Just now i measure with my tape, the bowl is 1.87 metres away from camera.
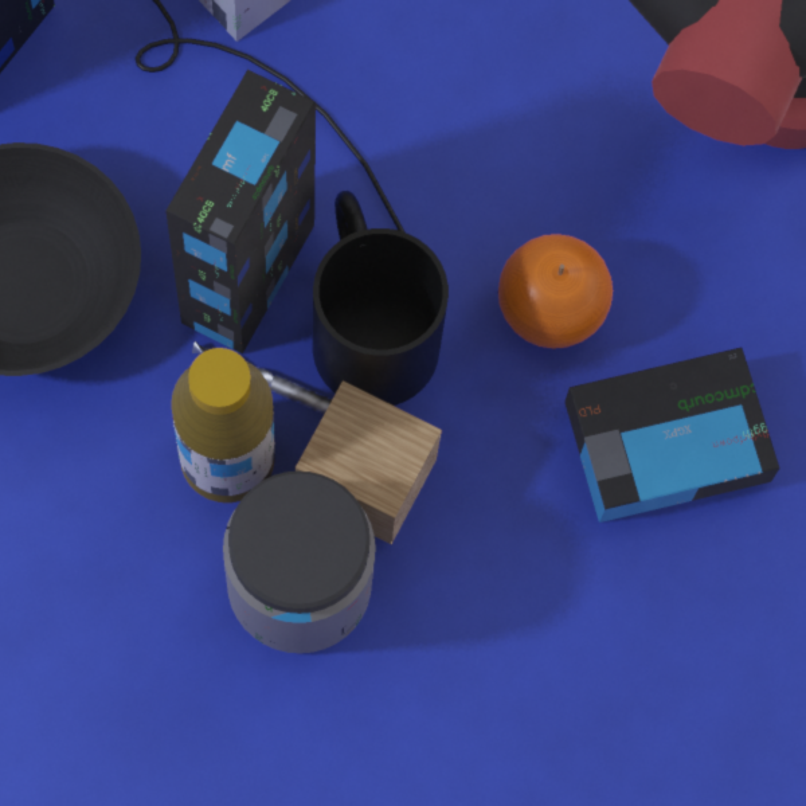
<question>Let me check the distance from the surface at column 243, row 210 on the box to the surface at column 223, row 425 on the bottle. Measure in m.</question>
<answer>0.14</answer>
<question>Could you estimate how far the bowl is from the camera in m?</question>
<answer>1.87</answer>
